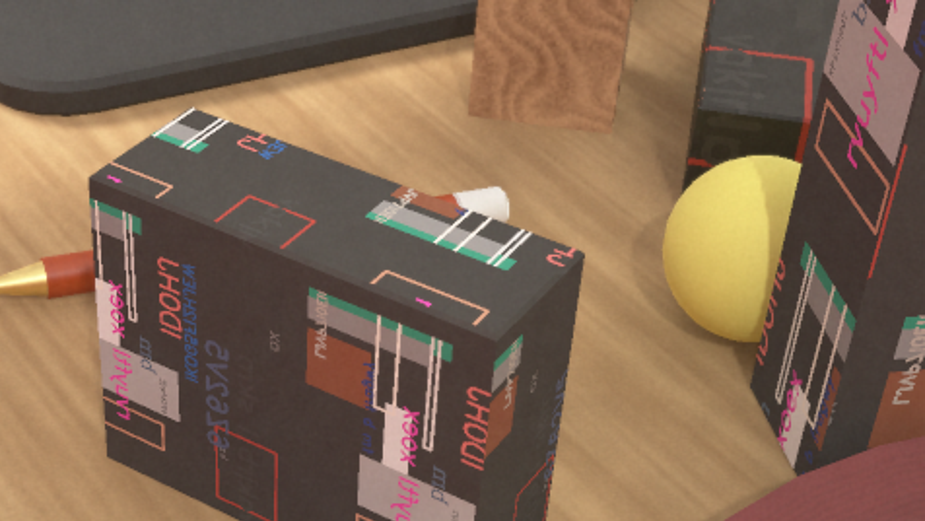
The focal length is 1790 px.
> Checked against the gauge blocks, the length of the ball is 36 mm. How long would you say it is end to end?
Along its longest axis, the ball measures 36 mm.
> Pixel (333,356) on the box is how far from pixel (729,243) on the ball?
The segment joining pixel (729,243) on the ball and pixel (333,356) on the box has a length of 107 mm.
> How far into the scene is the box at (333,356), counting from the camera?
Measured from the camera, the box at (333,356) is 305 mm away.
